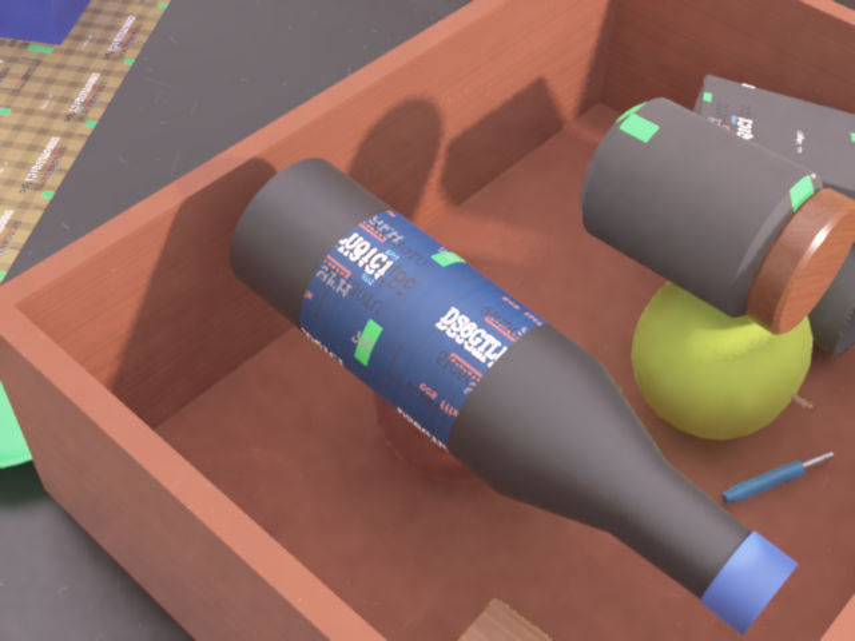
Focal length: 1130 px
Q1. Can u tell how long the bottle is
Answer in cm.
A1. 23.1

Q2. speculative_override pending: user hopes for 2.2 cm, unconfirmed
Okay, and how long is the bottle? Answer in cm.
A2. 23.1

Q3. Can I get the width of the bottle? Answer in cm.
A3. 5.8

